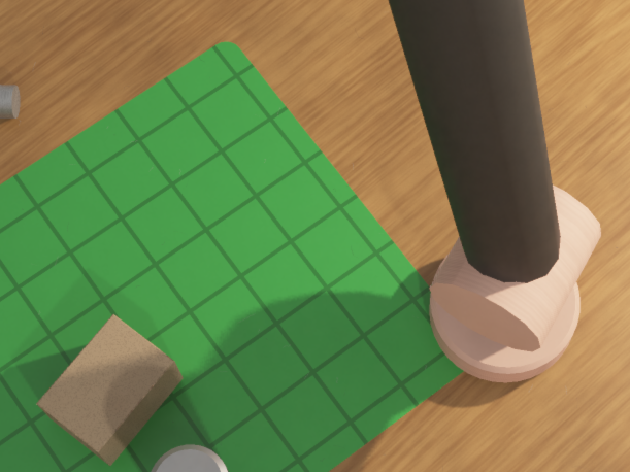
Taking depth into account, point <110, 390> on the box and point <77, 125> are 9.6 inches apart.
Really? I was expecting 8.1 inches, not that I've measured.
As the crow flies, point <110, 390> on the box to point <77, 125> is 9.6 inches.
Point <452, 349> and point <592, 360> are 4.5 inches apart.
